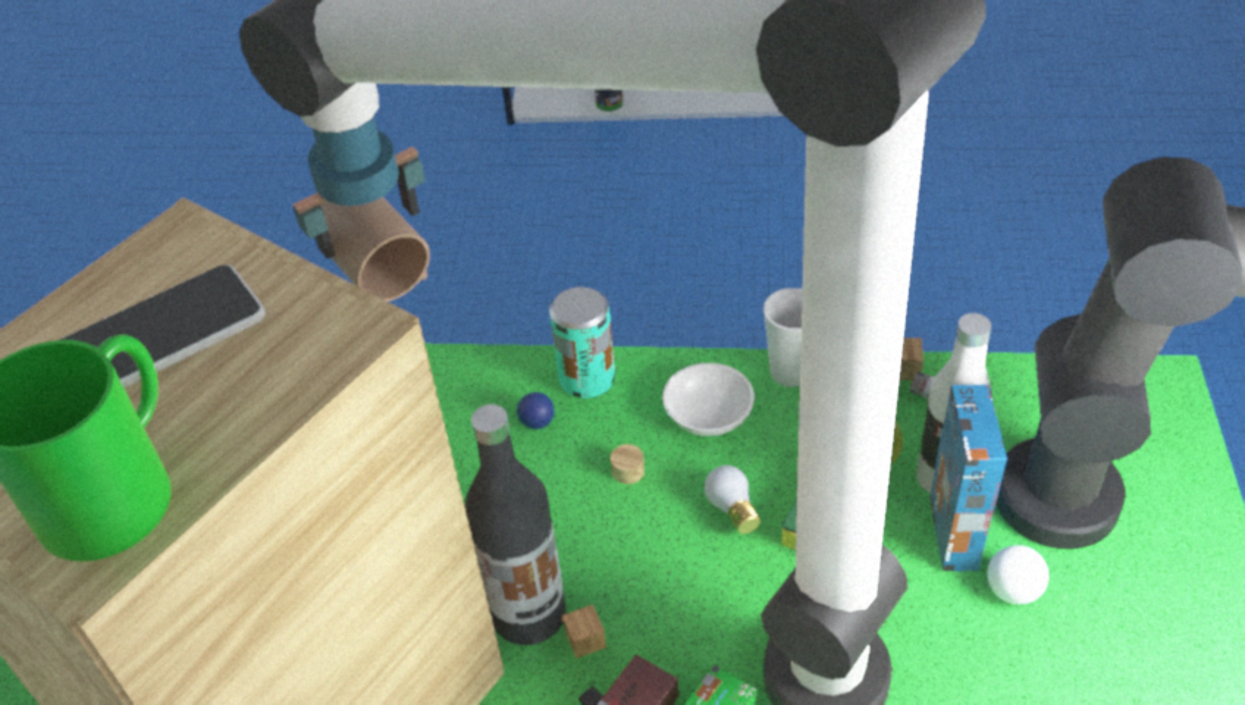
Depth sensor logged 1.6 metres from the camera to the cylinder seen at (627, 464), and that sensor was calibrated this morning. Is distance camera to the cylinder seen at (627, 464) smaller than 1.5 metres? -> no
